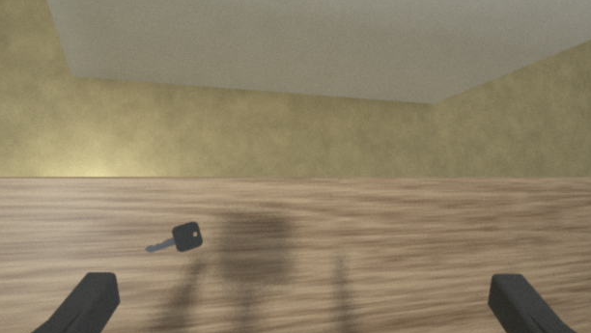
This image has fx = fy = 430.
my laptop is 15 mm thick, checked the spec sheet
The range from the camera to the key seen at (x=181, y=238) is 357 mm.
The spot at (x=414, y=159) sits 1331 mm from the camera.
